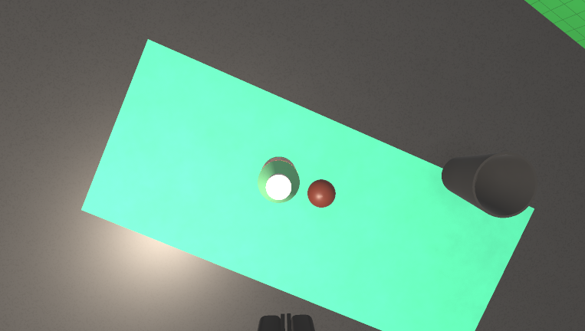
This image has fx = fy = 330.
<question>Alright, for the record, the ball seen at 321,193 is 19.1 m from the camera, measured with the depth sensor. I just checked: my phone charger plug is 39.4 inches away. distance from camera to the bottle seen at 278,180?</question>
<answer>15.3 inches</answer>
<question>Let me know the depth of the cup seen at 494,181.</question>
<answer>19.6 inches</answer>
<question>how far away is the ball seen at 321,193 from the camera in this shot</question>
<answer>It looks closer to 19.1 inches, so I'd double-check that 19.1 m.</answer>
